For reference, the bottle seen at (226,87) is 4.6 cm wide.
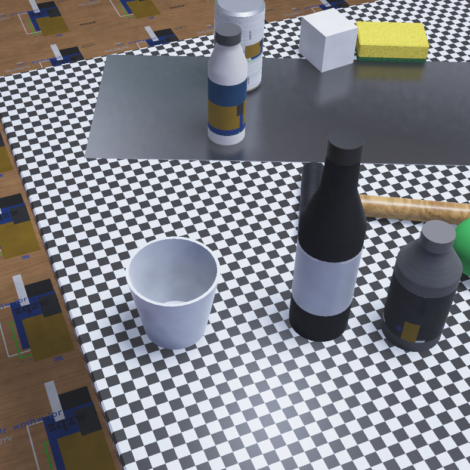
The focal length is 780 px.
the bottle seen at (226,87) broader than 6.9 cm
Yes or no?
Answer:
no
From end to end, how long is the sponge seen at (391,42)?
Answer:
It's 10.1 cm long.
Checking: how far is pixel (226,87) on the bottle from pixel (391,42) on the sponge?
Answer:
I get 31.5 cm.
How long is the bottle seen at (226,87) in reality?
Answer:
It's 15.3 cm long.
